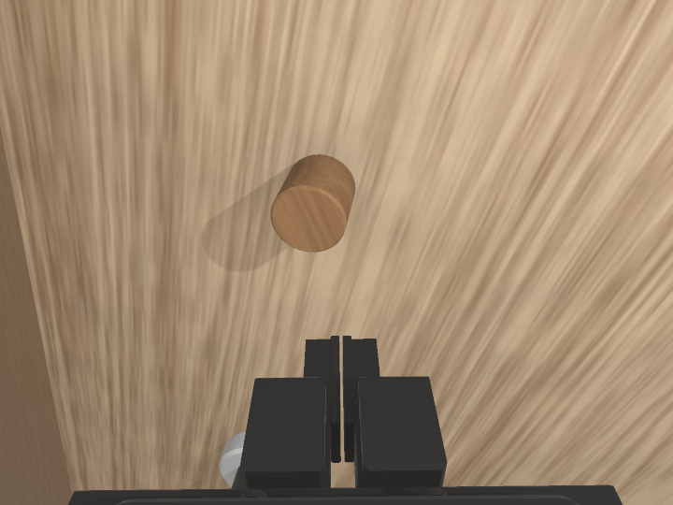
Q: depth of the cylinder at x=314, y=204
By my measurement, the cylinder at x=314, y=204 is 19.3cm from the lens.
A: 19.3cm
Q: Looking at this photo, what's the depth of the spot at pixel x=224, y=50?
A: 19.6cm
